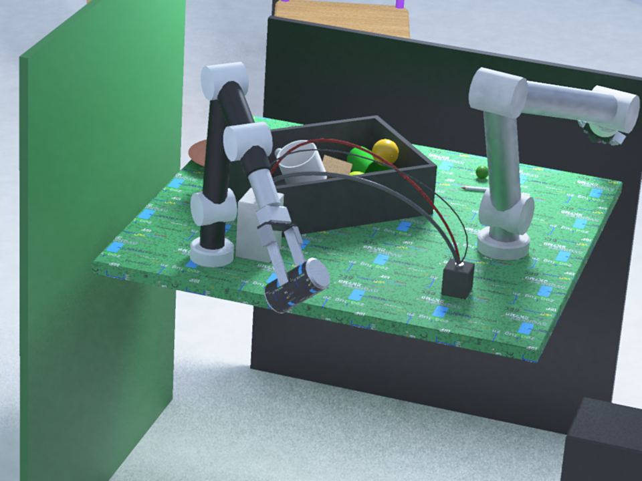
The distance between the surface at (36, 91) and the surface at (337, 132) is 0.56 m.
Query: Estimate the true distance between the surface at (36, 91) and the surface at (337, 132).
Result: That's given as 0.56 m.
